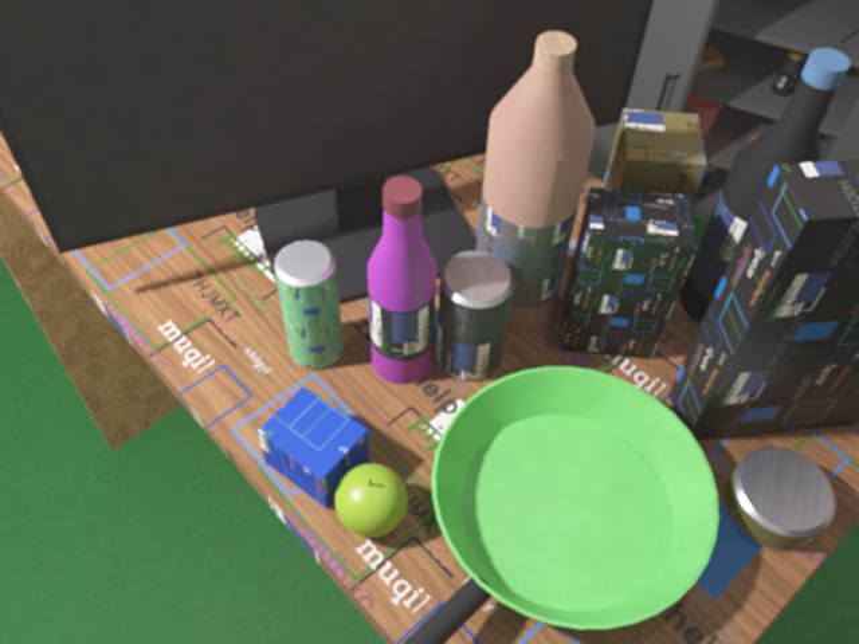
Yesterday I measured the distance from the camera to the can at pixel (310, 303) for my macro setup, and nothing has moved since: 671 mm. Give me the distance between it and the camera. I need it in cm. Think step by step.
Depth = 67.1 cm (given)
Answer: 67.1 cm
